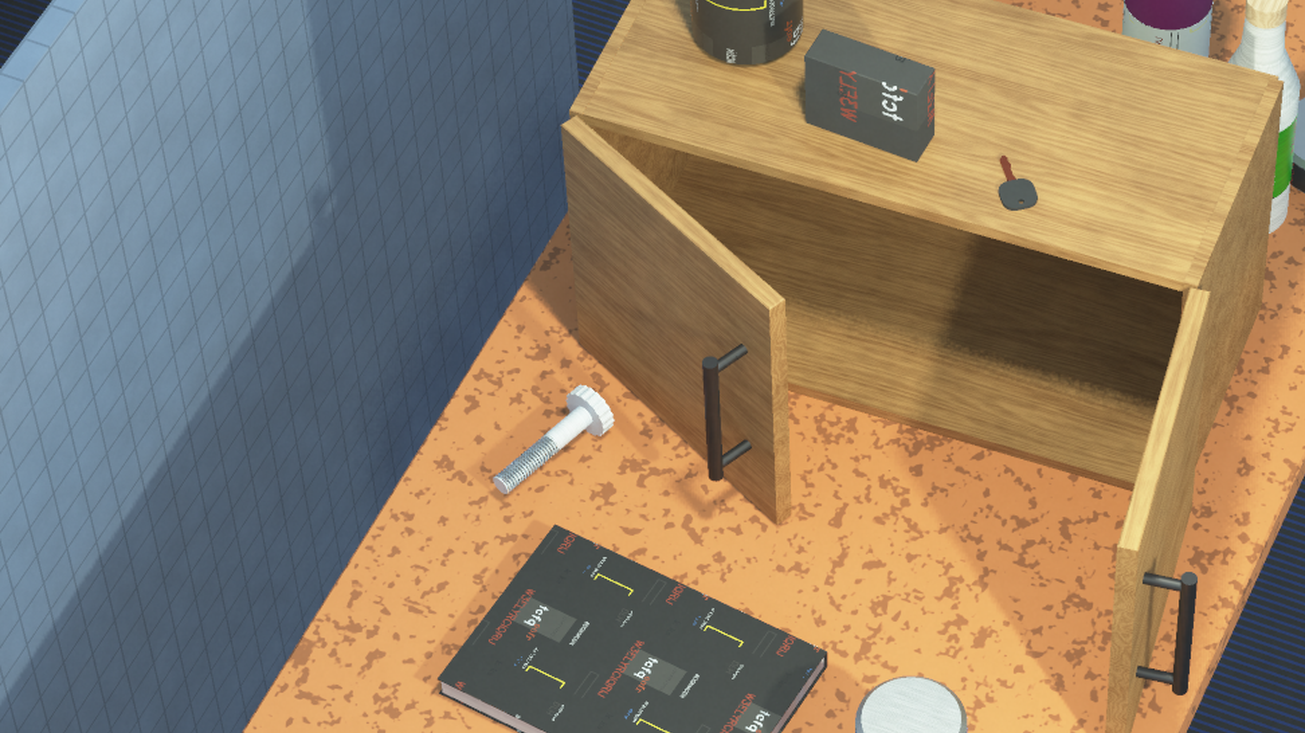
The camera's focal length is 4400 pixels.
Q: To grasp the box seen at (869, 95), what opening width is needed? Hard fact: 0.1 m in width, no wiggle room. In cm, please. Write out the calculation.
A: Actual size = 10.0 cm (from the question)
No estimate is needed, so the answer is 10.0 cm.
